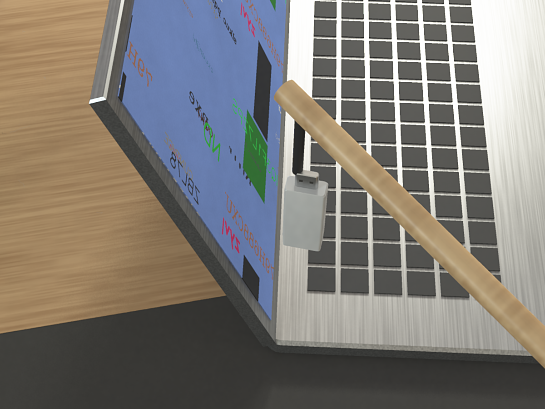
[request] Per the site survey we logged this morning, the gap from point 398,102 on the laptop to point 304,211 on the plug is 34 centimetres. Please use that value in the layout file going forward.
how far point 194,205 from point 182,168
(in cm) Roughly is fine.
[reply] 2 centimetres
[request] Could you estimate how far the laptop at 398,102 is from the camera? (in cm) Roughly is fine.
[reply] 70 centimetres
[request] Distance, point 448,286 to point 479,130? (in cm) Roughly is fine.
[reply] 12 centimetres
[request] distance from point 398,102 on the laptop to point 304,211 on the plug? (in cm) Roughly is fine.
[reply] 34 centimetres
